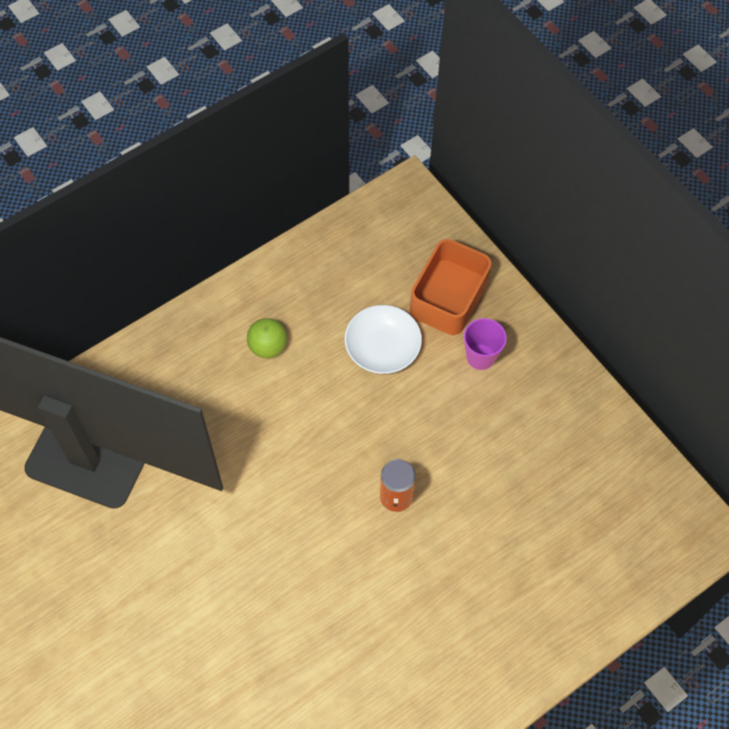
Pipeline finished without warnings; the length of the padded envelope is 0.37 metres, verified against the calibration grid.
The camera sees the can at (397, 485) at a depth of 2.28 metres.
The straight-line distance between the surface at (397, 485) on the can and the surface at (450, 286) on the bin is 0.52 metres.
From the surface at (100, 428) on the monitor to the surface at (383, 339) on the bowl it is 0.63 metres.
